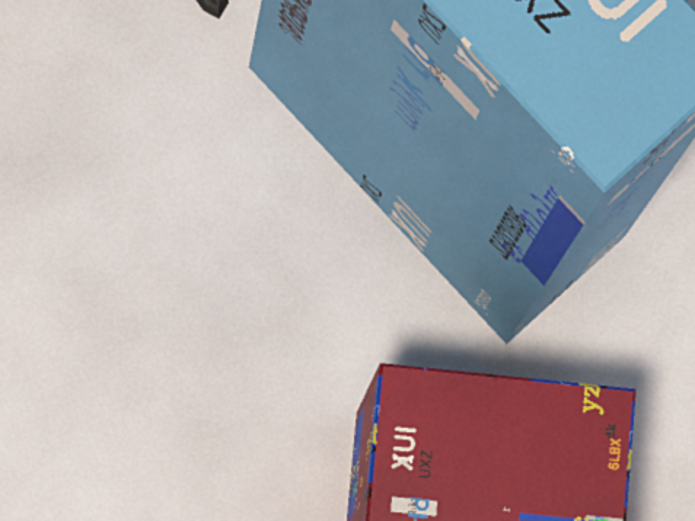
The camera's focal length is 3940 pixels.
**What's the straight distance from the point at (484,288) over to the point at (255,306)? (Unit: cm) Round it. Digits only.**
6

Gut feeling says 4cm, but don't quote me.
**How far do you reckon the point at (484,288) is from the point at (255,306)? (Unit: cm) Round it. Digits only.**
6

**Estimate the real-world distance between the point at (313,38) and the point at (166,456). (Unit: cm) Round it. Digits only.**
12

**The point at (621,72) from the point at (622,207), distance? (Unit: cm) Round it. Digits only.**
8

